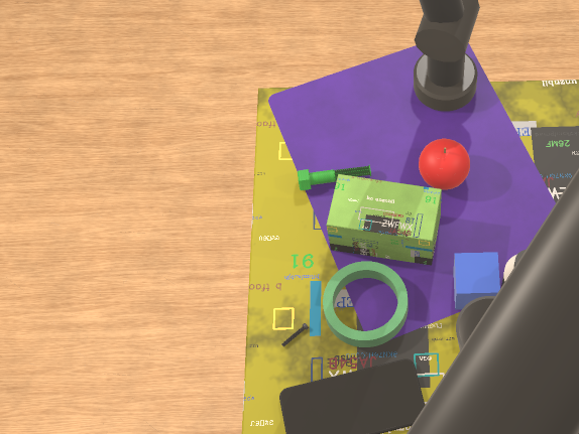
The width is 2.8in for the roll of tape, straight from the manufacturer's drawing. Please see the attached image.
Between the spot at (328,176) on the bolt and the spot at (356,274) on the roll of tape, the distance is 3.9in.
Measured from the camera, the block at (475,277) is 34.6in away.
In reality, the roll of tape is 2.8in wide.
